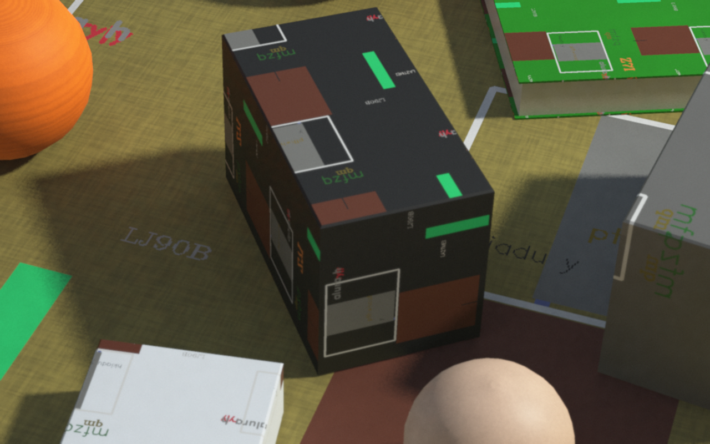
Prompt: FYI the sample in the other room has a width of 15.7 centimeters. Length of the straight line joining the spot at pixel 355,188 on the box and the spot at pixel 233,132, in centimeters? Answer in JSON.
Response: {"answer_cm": 10.1}

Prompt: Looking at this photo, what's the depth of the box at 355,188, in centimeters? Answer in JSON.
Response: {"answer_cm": 59.9}

